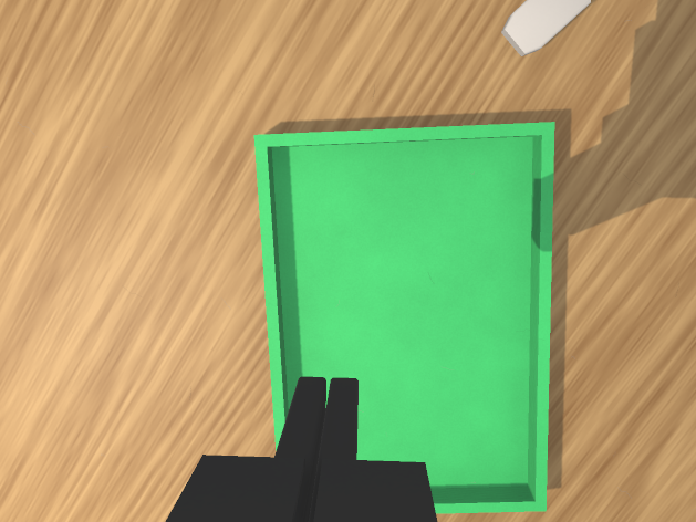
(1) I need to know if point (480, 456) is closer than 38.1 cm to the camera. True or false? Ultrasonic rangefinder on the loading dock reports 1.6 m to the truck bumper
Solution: True
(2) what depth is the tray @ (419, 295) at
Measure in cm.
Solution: 24.9 cm
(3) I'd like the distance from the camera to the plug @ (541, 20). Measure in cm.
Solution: 22.3 cm
